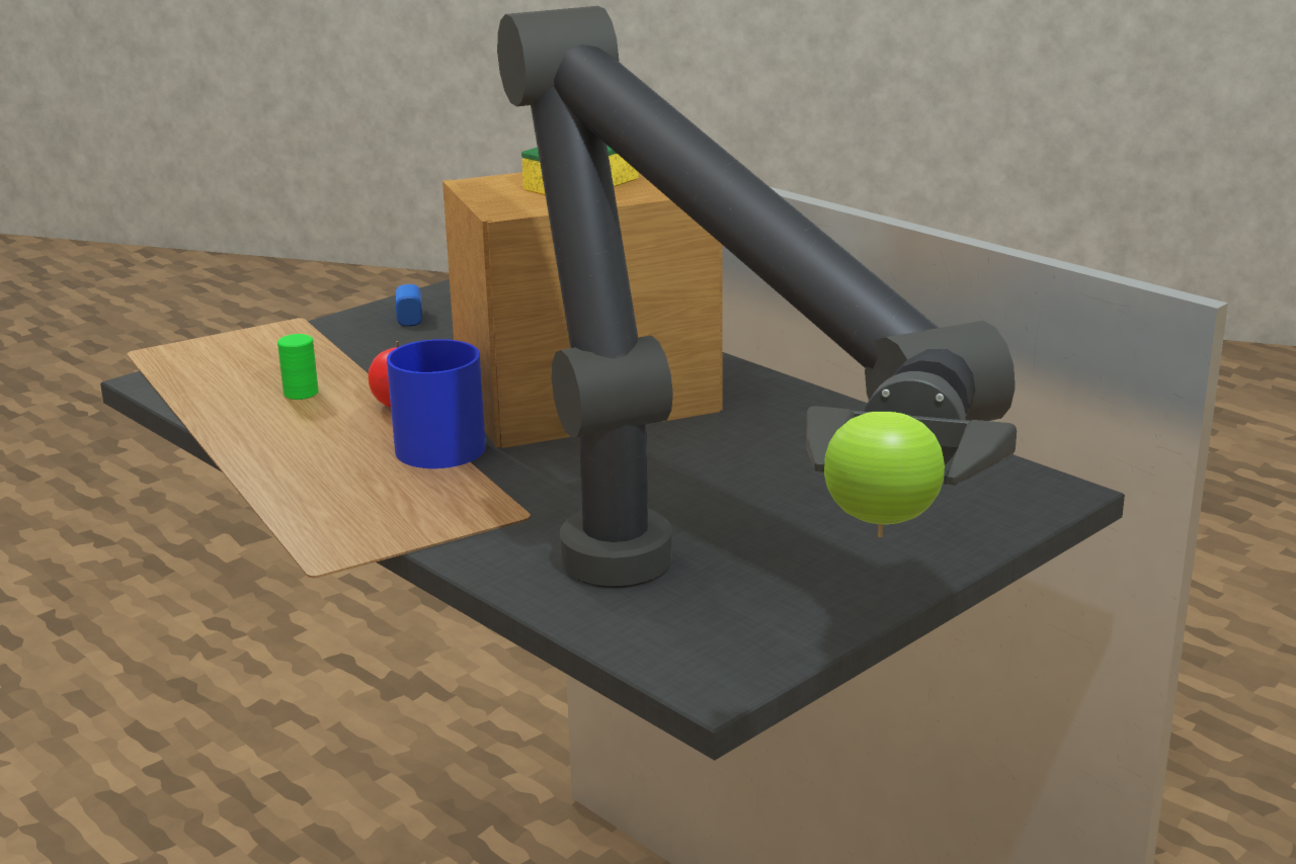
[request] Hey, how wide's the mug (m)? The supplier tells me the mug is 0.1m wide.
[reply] 0.1m
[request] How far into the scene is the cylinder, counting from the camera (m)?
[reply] The camera is 2m from the cylinder.
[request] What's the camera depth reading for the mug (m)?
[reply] The depth is 1.8m.
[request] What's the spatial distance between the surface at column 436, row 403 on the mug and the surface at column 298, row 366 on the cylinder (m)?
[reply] It comes to 0.3m.
